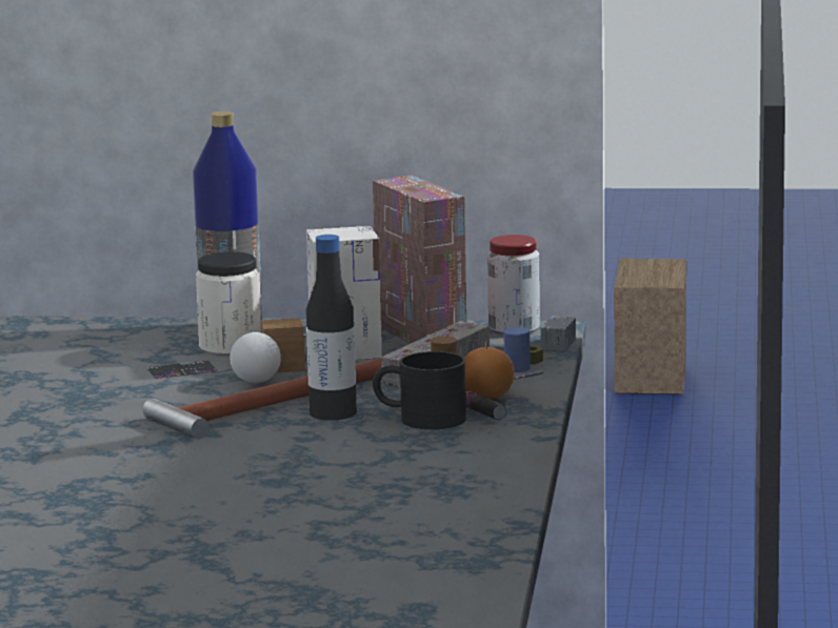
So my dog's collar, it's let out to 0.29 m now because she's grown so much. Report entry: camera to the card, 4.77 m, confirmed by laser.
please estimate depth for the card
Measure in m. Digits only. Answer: 4.77
